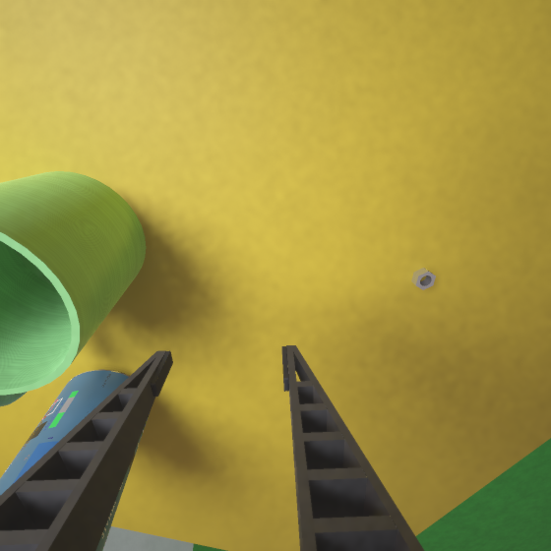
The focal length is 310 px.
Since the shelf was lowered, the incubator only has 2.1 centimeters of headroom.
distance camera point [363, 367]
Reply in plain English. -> Its depth is about 25.5 centimeters.
